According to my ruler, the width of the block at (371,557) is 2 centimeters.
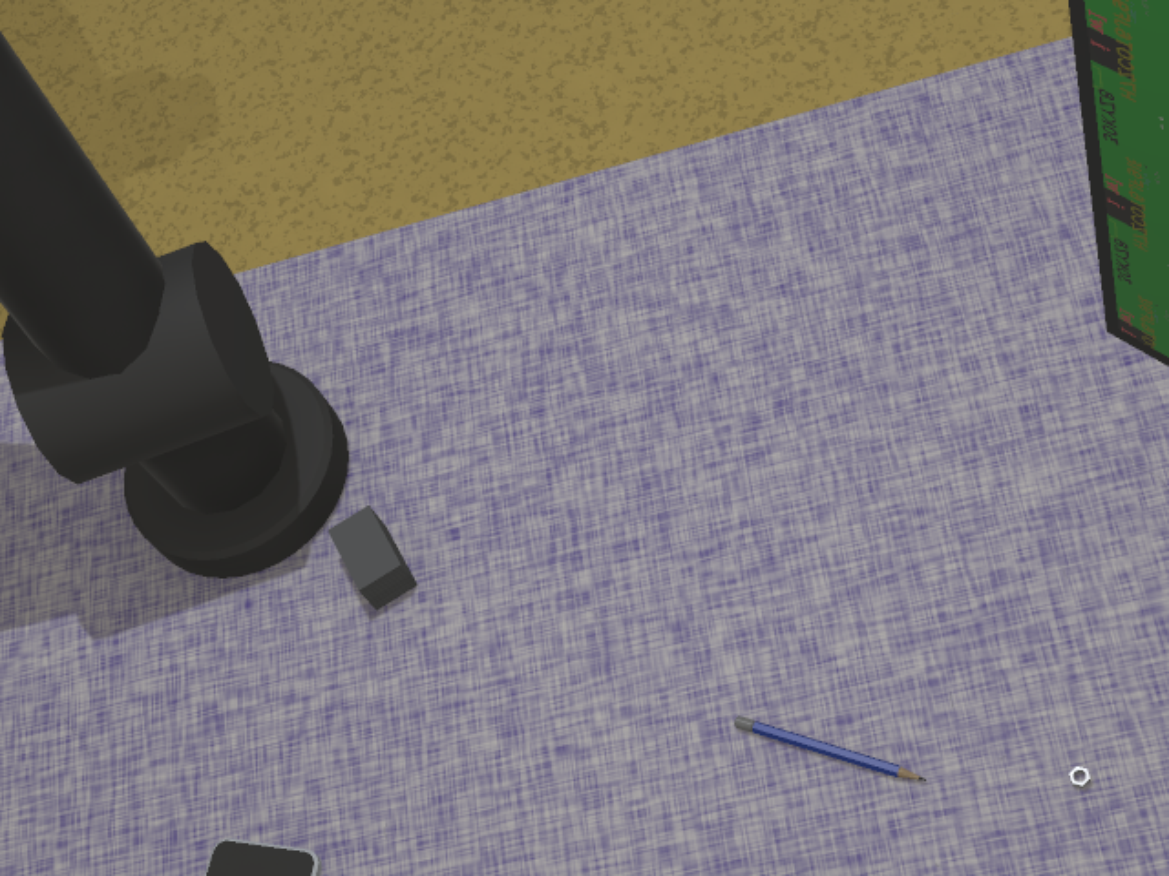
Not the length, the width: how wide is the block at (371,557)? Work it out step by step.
Real size = 2.0 cm (given)
No estimate is needed, so the answer is 2.0 cm.
